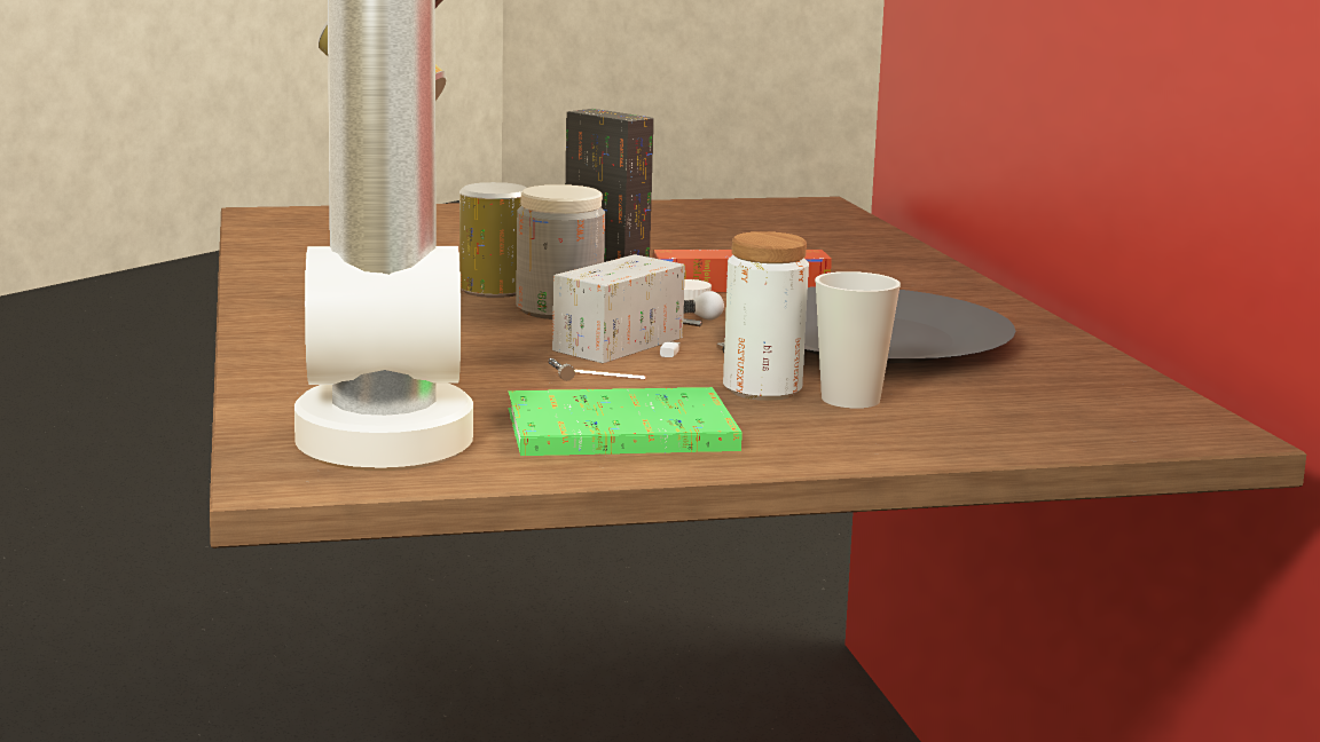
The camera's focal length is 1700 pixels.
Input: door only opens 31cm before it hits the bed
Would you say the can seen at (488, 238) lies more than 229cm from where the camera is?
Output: no
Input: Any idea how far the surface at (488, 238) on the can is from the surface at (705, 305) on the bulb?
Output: 24cm
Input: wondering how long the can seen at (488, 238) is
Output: 12cm
